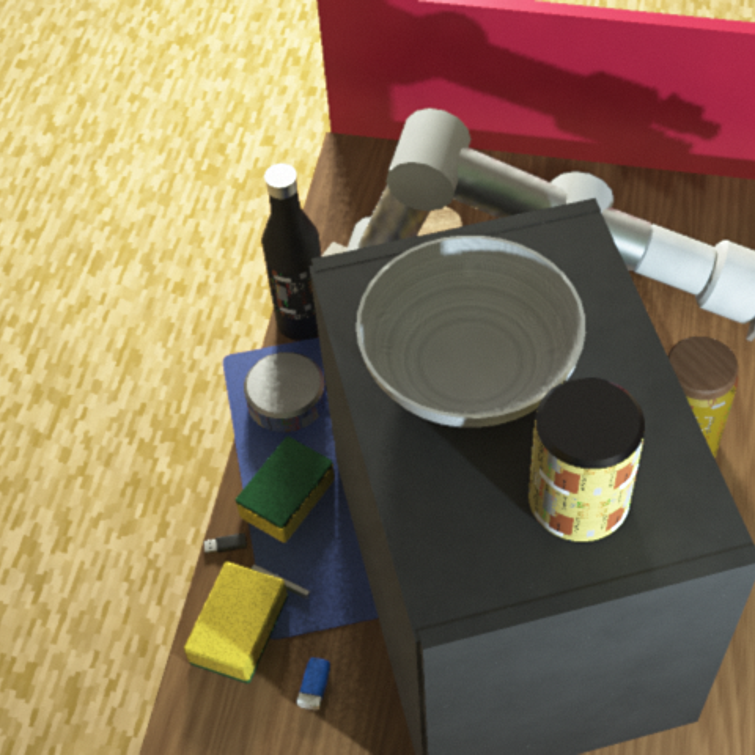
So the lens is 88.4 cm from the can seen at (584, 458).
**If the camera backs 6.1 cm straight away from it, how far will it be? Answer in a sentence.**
It works out to 94.5 cm.

